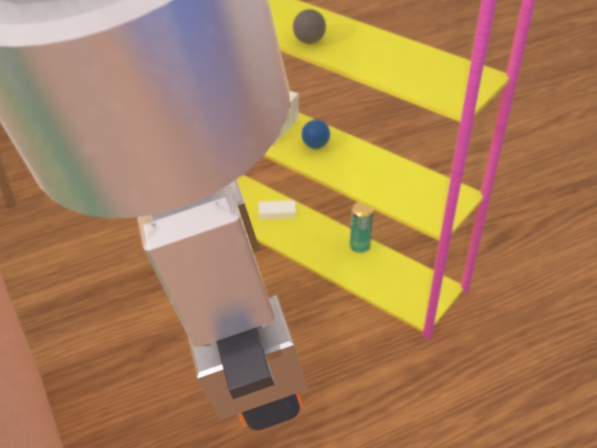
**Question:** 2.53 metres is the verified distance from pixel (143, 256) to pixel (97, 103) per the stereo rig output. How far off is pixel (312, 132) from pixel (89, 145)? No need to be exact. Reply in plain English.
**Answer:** 2.18 metres

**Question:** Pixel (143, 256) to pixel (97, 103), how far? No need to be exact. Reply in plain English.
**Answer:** Using the given value, 2.53 metres.

